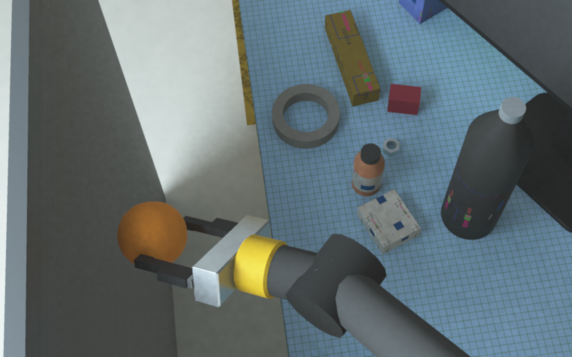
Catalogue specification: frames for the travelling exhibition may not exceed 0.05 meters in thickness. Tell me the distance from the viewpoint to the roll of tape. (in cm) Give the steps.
Real size ~ 11.1 cm
Edges: (271, 114), (339, 118)
Size in pixels = sqrt((339 - 271)**2 + (118 - 114)**2) = 68 px
Focal length ~ 820 px
Depth = focal length * real size / size in pixels = 820 * 11.1 / 68 = 133.9 cm
